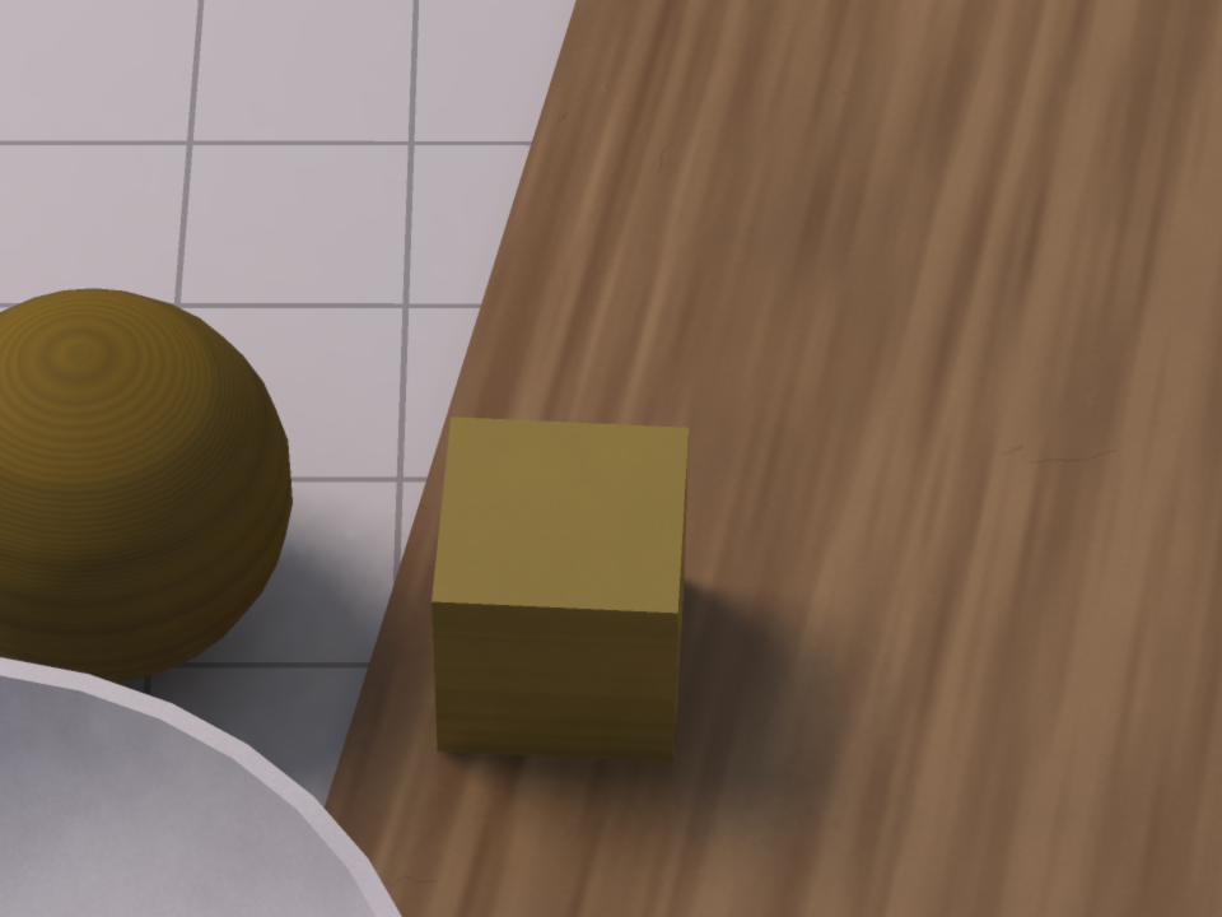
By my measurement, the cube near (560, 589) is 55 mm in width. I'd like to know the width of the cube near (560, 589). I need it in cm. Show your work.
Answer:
Real size = 5.5 cm, as given
Answer: 5.5 cm
